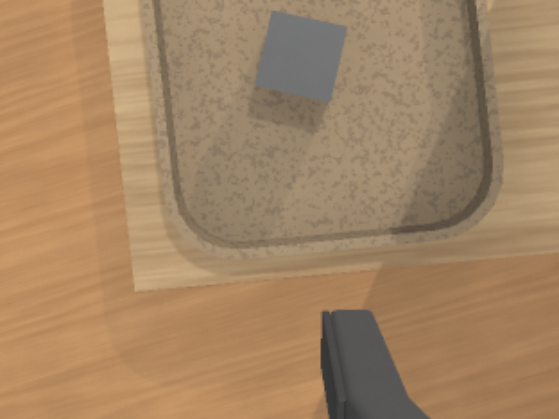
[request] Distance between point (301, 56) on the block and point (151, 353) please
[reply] 16.1 centimetres
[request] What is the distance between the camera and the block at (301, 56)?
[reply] 39.8 centimetres
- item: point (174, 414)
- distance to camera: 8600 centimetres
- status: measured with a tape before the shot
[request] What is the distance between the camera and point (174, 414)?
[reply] Roughly 45.8 centimetres. The 8600 centimetres figure must have the wrong number or unit.
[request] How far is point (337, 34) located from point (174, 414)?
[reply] 19.6 centimetres
